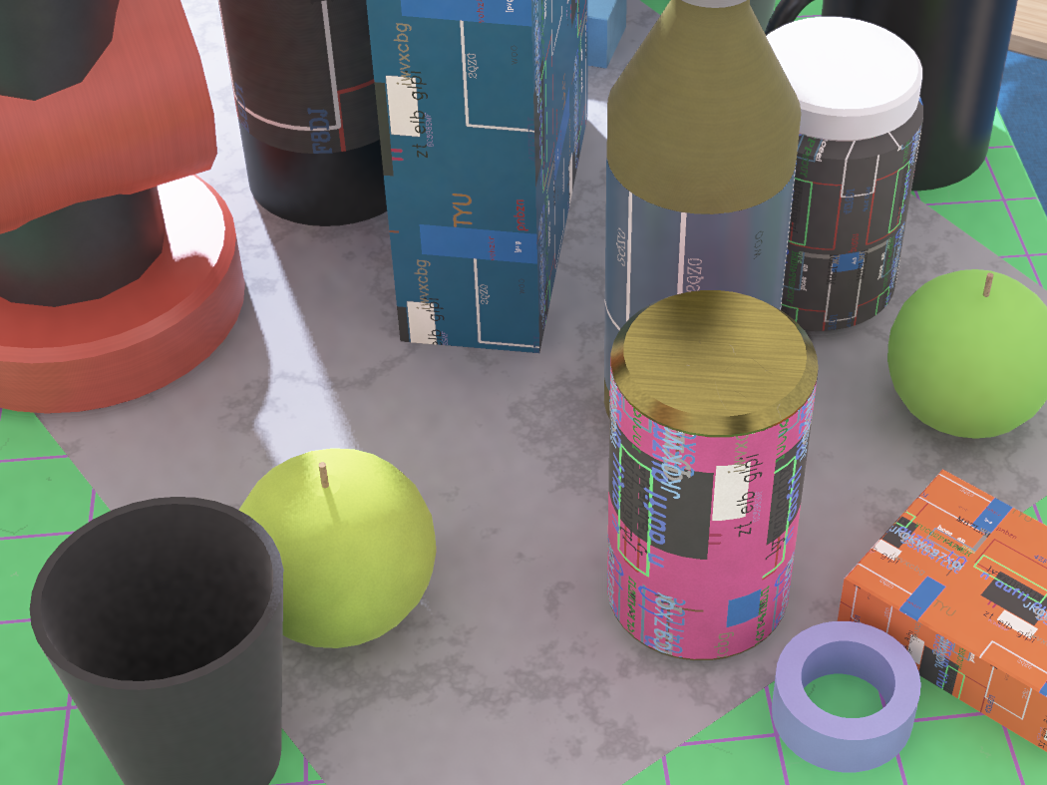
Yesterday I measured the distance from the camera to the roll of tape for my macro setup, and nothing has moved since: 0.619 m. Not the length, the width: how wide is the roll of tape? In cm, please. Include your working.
Depth ≈ 61.9 cm, as given
Edges: (774, 687), (916, 705)
Apparent span = √((916 - 774)² + (705 - 687)²) = 143 px
Focal length ≈ 1780 px
Real span = depth × apparent span / focal length = 61.9 × 143 / 1780 = 5.0 cm
